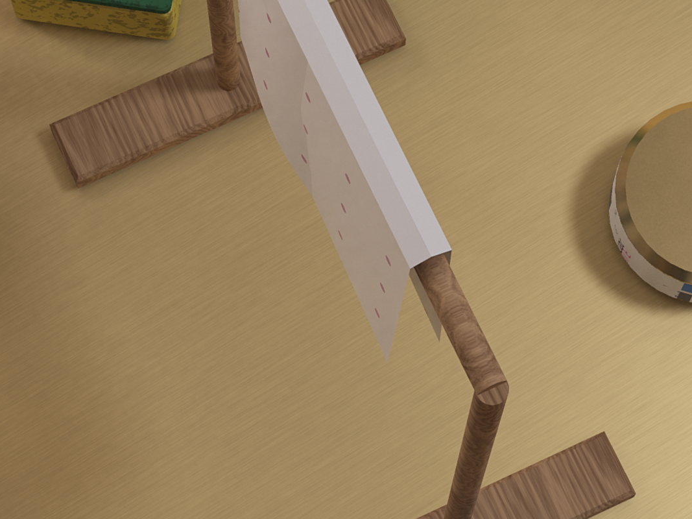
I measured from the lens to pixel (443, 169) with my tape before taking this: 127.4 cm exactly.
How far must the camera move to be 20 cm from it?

It works out to 107.4 cm.

